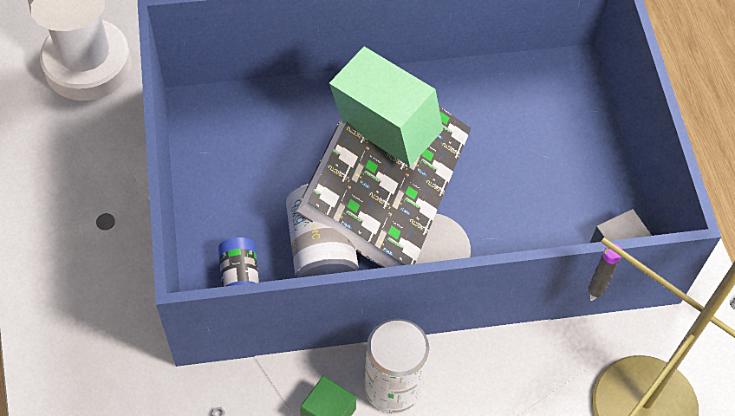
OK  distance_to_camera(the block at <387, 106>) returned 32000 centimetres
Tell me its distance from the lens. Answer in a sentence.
Roughly 129.5 centimetres. The 32000 centimetres figure must have the wrong number or unit.

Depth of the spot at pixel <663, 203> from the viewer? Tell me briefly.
Looks like 138.4 centimetres.

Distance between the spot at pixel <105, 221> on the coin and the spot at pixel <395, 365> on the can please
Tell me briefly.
Just about 43.5 centimetres.

